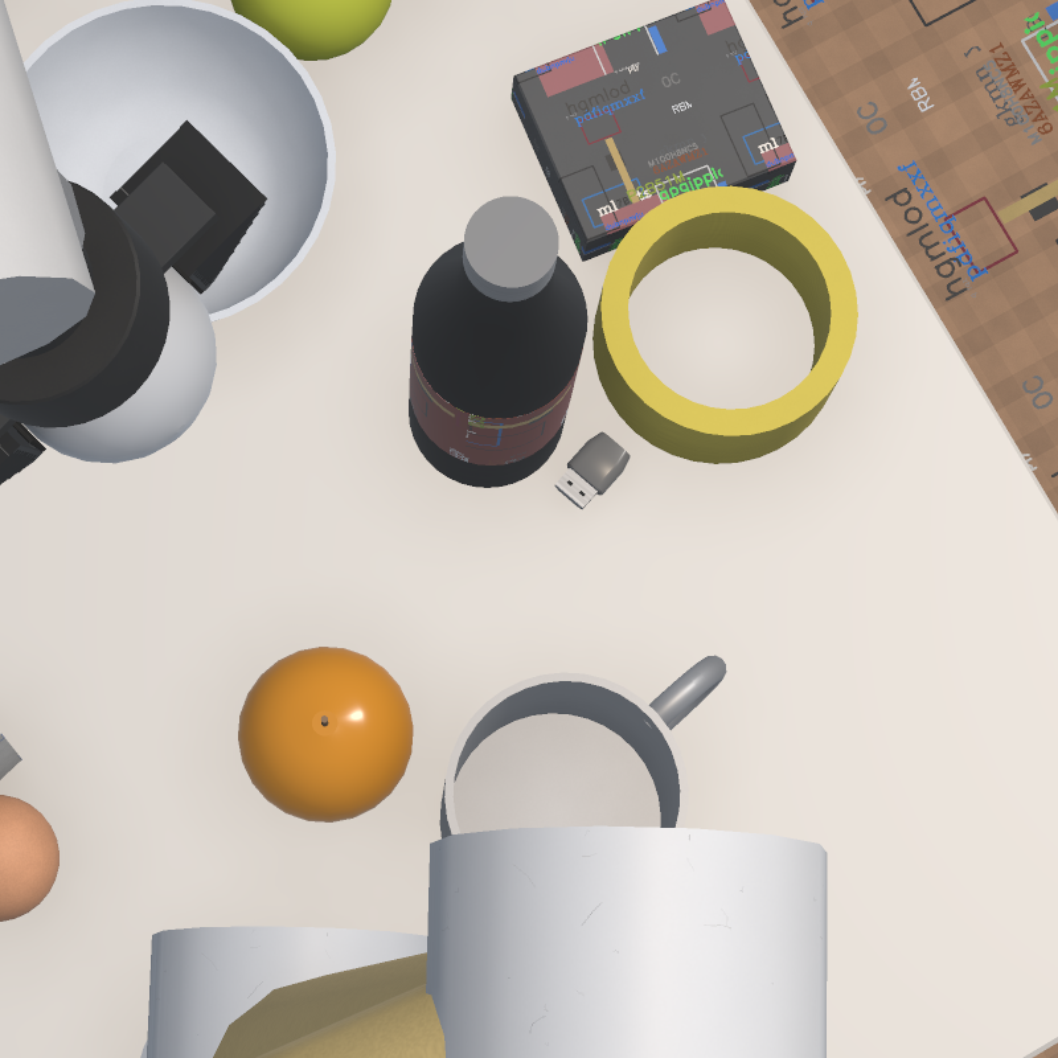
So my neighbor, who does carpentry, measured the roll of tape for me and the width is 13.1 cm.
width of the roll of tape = 13.1 cm
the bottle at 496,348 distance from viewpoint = 152.2 cm
